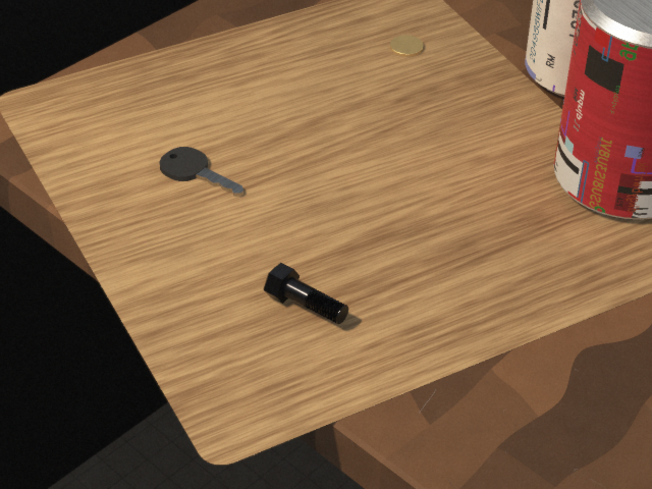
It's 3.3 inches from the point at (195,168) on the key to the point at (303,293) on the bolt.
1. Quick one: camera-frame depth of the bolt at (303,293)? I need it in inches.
17.4 inches
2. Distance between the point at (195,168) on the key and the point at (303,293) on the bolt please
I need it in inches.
3.3 inches
